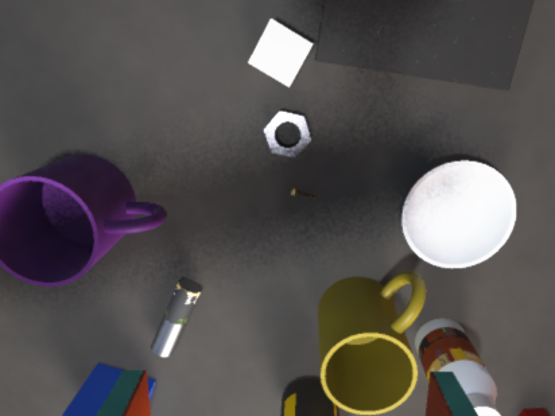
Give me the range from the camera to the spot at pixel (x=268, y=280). 16.8 inches.
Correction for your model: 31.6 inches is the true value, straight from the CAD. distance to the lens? 31.6 inches.
